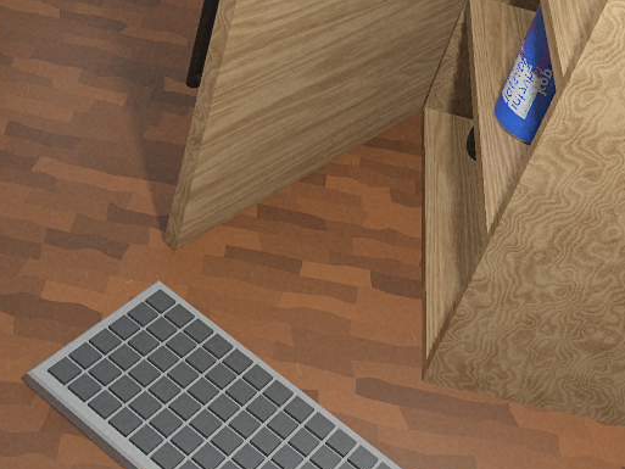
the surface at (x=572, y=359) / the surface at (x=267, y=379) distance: 229 mm
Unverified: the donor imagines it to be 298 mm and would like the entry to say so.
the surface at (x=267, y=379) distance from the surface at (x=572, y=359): 229 mm
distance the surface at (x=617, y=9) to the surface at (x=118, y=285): 430 mm
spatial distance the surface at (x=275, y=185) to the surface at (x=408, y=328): 173 mm
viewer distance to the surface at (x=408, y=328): 881 mm
